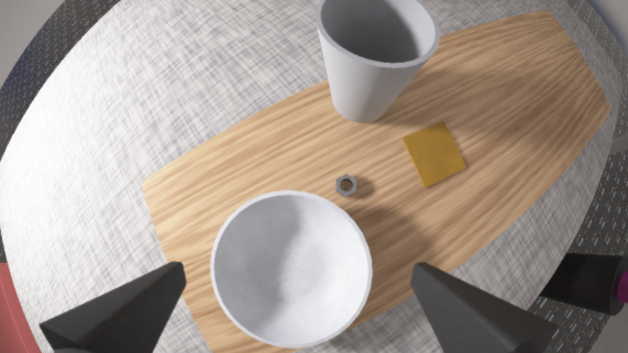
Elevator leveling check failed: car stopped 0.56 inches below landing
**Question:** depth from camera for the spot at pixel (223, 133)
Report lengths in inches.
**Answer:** 8.7 inches.

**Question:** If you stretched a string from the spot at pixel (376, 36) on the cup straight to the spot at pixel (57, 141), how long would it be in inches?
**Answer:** 16.9 inches.

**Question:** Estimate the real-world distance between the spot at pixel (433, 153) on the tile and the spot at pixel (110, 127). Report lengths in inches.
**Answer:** 13.7 inches.

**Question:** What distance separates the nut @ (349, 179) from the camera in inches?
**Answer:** 7.9 inches.

